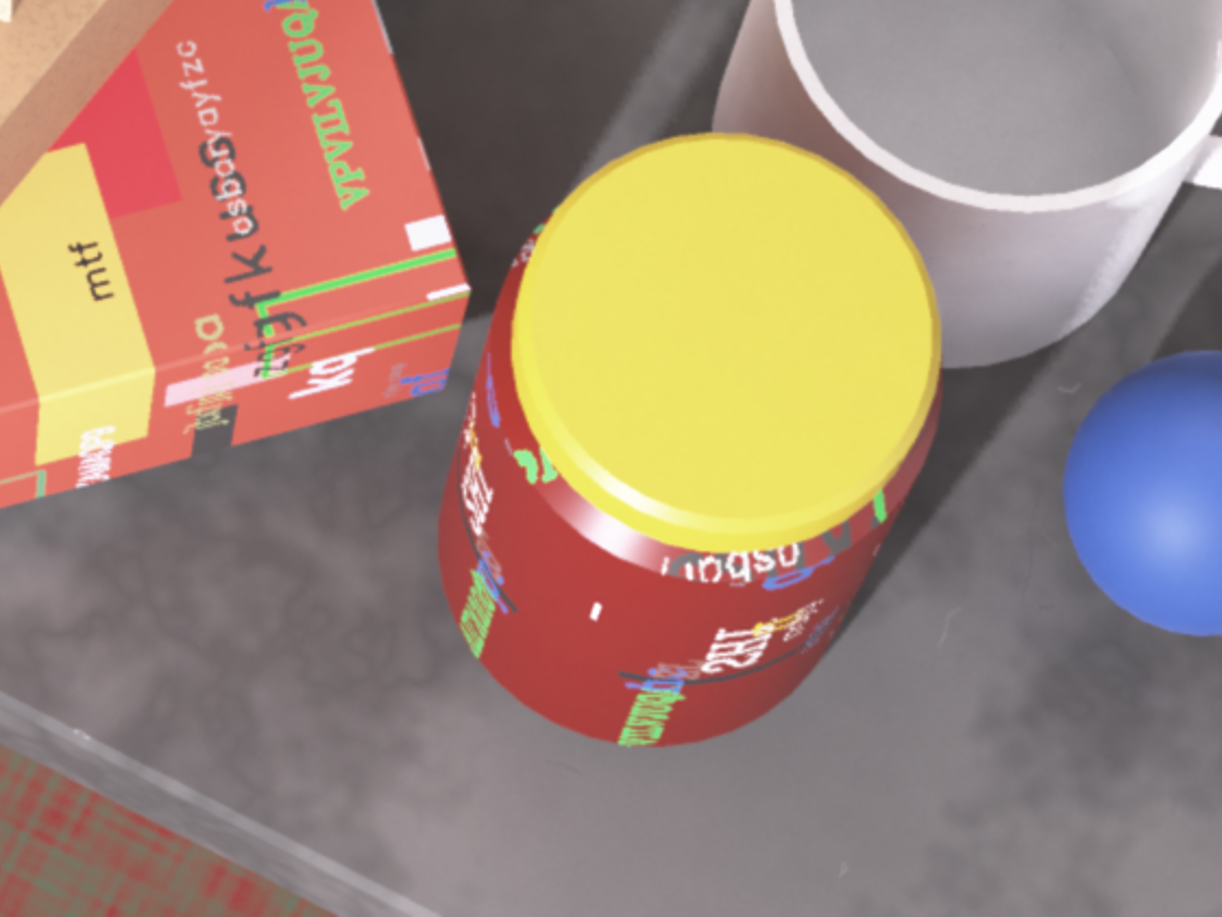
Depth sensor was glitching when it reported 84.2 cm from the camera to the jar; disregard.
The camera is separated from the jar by 103.5 cm.
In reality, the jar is 7.7 cm wide.
